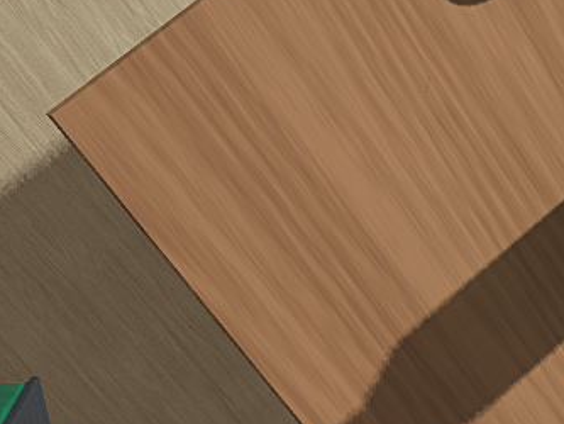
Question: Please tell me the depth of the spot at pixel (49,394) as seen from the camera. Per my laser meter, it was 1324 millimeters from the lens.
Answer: 1324 millimeters

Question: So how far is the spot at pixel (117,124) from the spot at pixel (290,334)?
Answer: 125 millimeters

